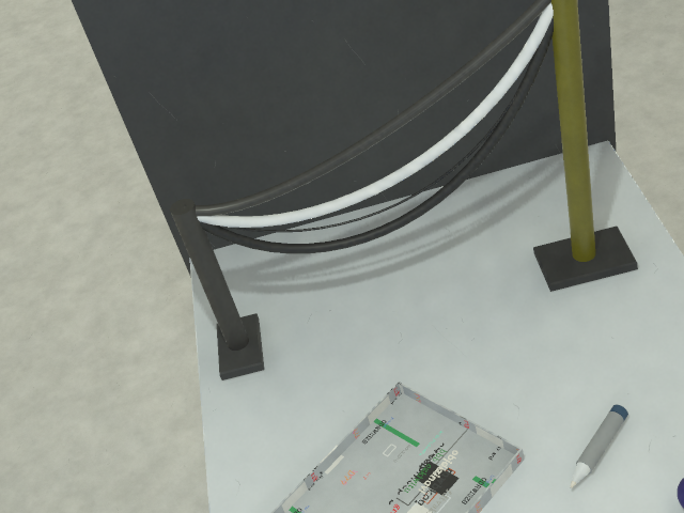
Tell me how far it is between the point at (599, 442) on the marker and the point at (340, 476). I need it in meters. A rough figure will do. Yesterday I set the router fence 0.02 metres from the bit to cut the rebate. Looks like 0.29 metres.
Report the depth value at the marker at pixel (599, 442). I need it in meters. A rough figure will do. I'd estimate 1.11 metres.
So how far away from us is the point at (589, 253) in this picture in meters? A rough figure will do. I'd say 1.31 metres.
